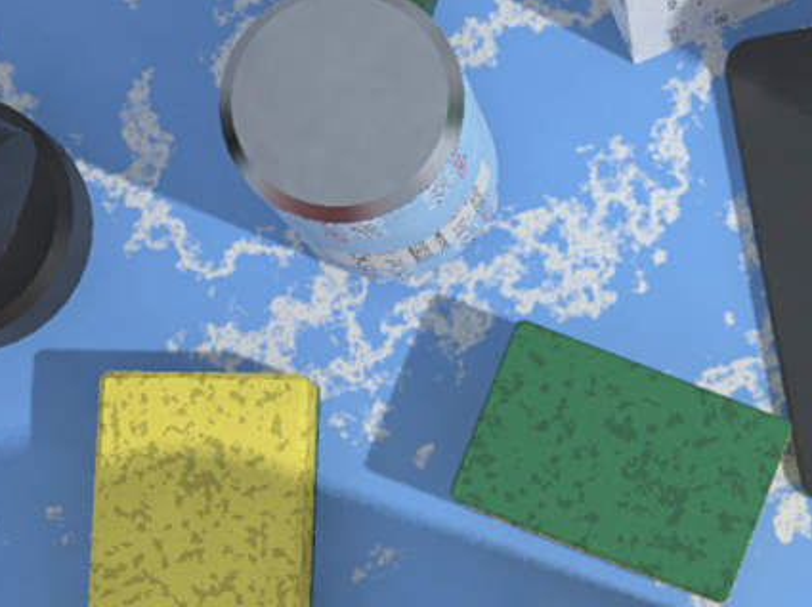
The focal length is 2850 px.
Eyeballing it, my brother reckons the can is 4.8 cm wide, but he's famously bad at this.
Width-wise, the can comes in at 6.4 cm.
